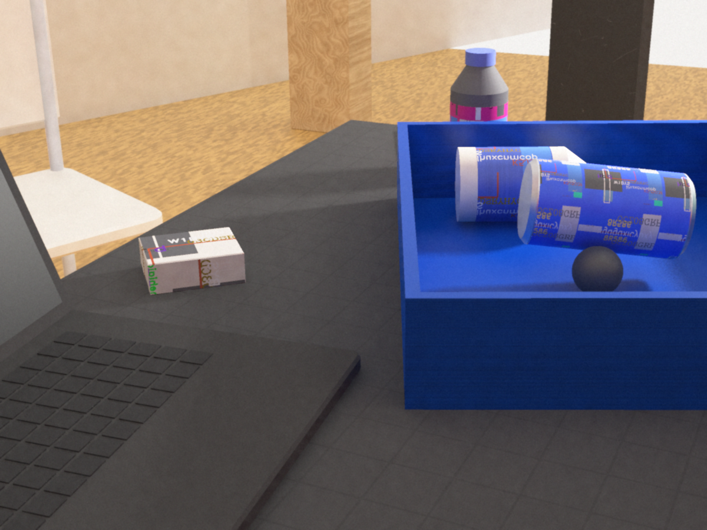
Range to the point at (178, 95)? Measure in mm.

4710 millimetres.

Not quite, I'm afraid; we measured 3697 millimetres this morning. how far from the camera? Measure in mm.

3697 millimetres.

